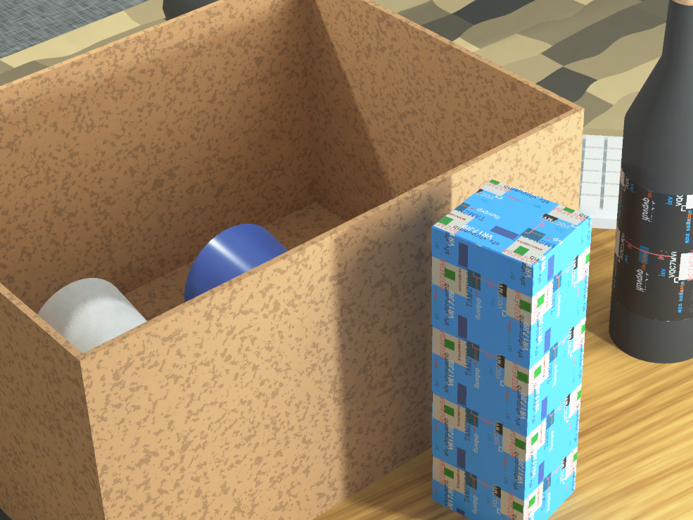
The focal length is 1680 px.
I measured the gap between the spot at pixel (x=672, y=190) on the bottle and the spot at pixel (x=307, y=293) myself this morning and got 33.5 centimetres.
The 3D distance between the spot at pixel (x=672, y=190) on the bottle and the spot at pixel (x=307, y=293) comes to 33.5 centimetres.
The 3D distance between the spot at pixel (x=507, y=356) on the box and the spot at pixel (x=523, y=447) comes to 7.8 centimetres.
